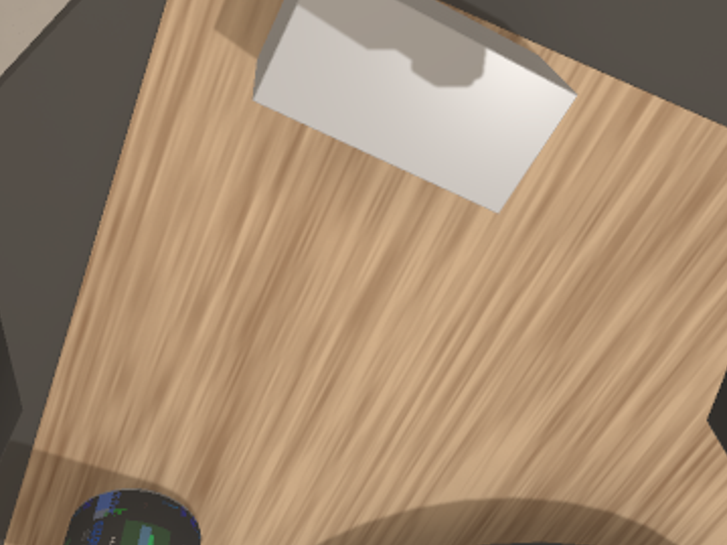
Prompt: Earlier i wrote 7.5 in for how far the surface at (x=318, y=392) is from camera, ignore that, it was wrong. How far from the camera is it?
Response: 11.4 in

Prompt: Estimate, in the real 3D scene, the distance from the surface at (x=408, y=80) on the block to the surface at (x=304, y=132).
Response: 2 in

